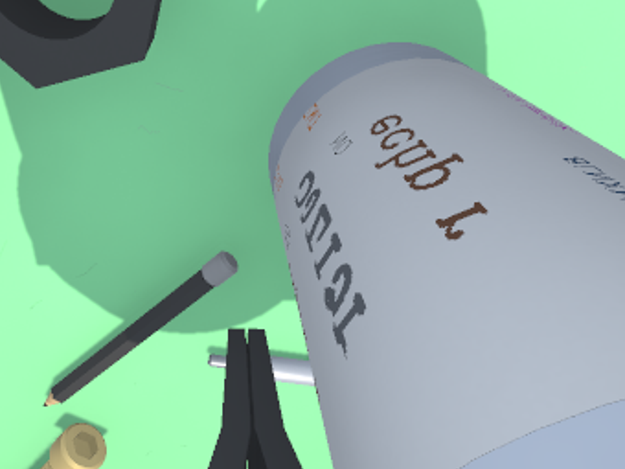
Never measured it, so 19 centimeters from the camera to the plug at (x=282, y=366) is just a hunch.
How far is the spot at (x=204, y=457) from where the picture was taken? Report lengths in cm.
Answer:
19 centimeters
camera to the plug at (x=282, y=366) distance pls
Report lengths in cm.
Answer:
16 centimeters
